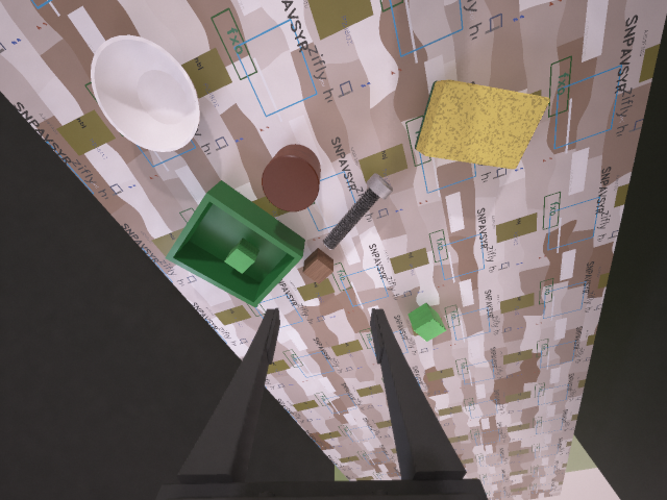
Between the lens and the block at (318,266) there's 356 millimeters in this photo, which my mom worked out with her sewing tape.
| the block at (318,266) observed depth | 356 millimeters |
